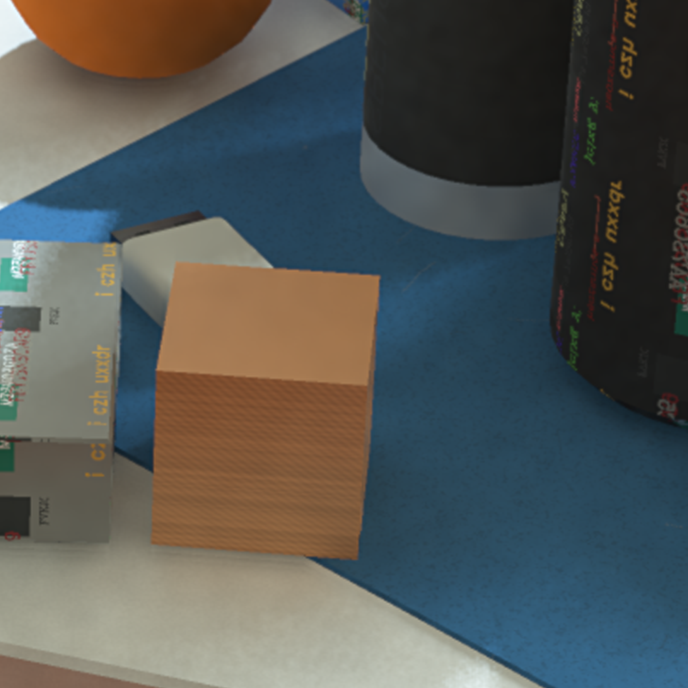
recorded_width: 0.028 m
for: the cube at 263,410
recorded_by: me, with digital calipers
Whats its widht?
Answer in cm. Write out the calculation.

Physical size = 2.8 cm (from the question)
Answer: 2.8 cm
